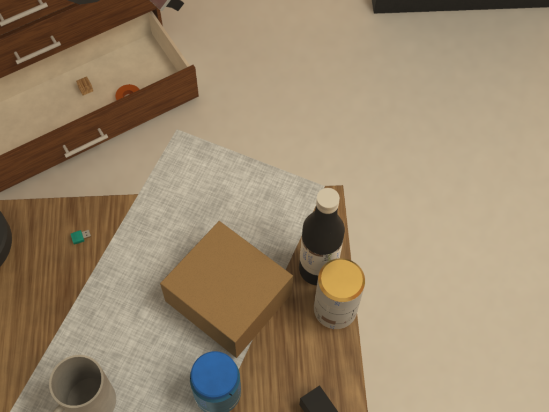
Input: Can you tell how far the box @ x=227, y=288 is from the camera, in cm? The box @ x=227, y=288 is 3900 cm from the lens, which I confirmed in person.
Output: Roughly 119.1 cm. The 3900 cm figure must have the wrong number or unit.
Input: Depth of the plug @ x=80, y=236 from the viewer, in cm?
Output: about 130 cm
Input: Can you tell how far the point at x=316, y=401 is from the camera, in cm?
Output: about 115.3 cm
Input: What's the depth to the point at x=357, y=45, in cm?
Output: about 241.6 cm
